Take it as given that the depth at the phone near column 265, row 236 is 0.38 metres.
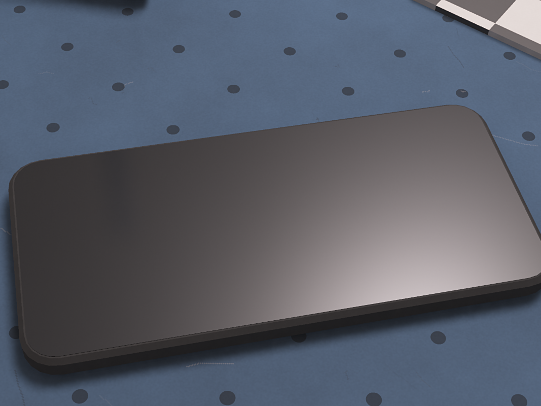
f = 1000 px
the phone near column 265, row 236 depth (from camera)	0.38 metres.
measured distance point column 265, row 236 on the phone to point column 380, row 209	0.047 metres.
